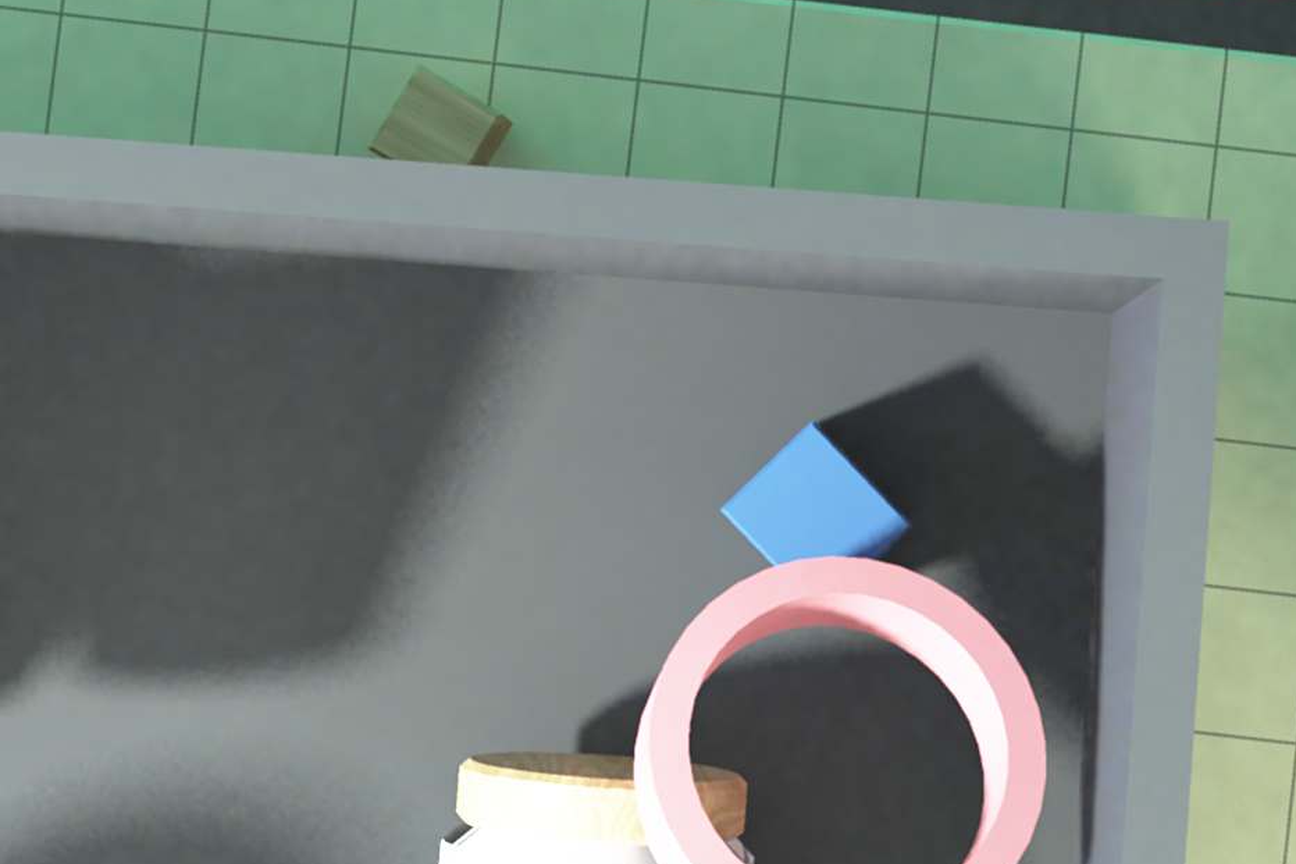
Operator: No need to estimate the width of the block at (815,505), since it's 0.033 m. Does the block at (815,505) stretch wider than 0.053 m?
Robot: Nope.
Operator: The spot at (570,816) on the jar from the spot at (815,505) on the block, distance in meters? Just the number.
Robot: 0.104
